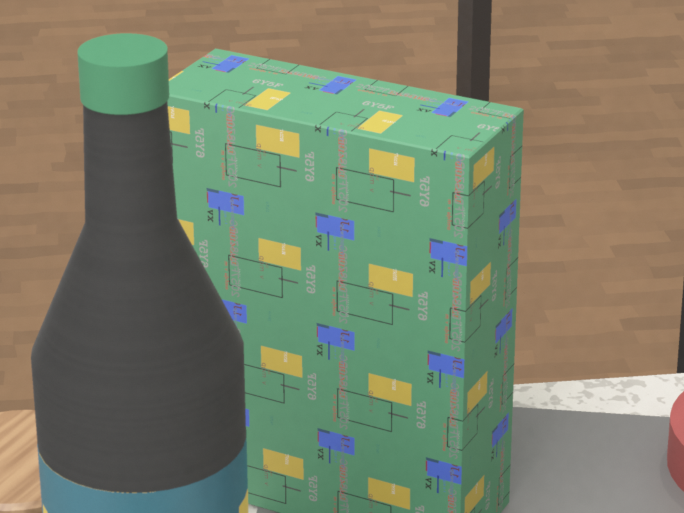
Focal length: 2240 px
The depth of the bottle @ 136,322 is 30in.
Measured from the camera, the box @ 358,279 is 38in away.
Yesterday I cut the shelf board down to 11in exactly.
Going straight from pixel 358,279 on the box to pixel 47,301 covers 90in.
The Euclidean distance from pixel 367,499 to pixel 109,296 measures 11in.
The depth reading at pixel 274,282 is 39in.
